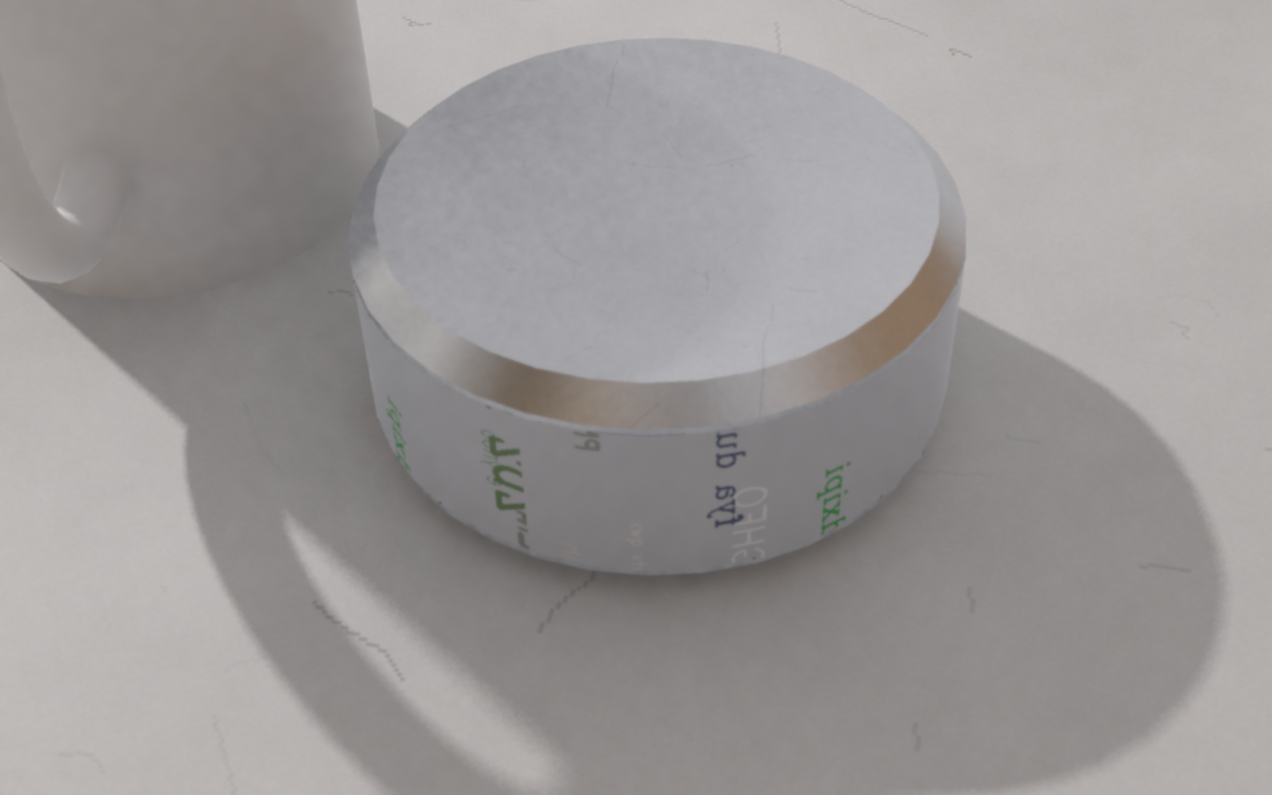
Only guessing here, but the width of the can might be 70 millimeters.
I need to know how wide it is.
79 millimeters.
